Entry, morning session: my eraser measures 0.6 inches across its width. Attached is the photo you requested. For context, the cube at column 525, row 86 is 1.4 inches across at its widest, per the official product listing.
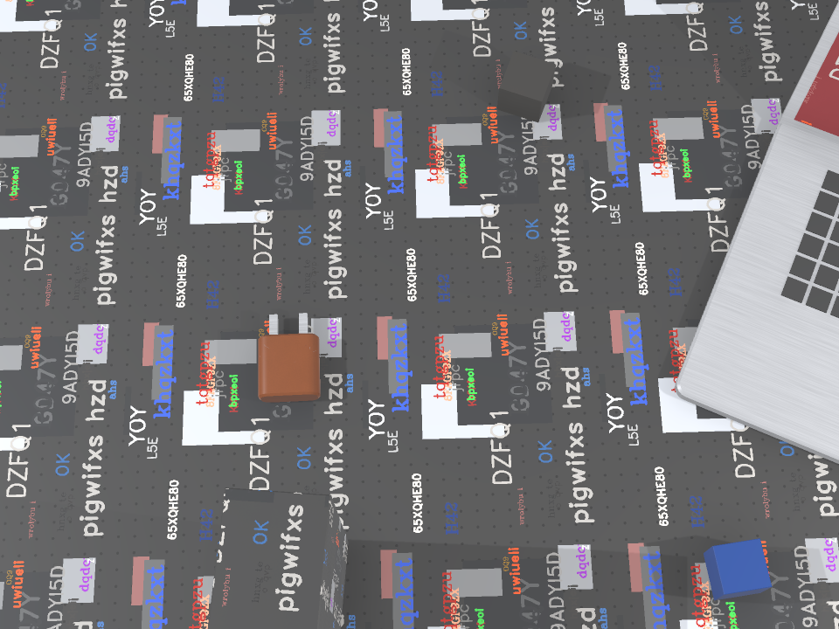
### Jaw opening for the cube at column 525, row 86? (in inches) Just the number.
1.4

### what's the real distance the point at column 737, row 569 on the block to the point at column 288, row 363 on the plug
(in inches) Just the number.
13

